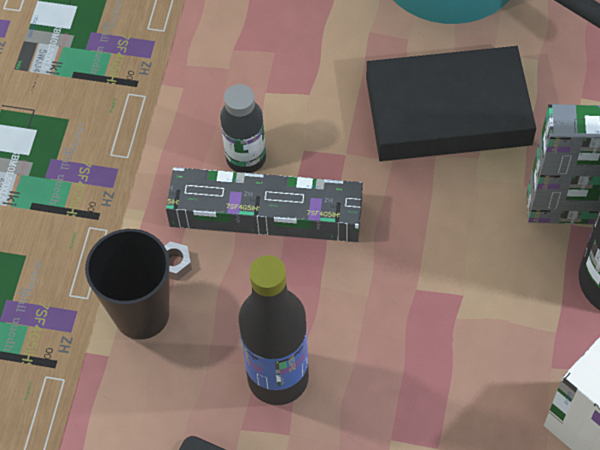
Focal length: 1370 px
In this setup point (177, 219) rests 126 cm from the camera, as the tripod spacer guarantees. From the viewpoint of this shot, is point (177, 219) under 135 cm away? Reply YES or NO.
YES.
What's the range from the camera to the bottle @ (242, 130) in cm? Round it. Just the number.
123
